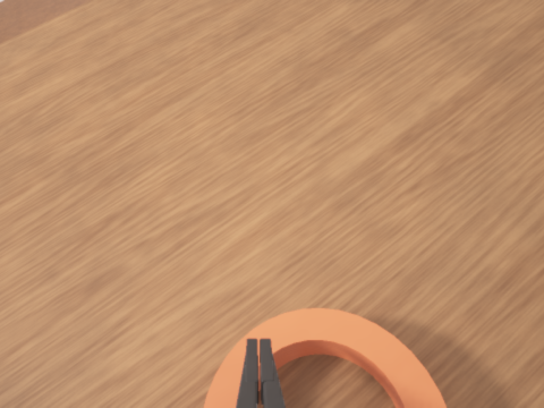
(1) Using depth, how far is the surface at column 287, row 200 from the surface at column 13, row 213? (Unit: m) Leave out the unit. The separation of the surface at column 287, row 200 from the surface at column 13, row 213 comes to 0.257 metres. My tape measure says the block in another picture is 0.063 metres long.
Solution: 0.257
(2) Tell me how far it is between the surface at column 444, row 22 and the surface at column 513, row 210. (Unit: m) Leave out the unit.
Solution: 0.242
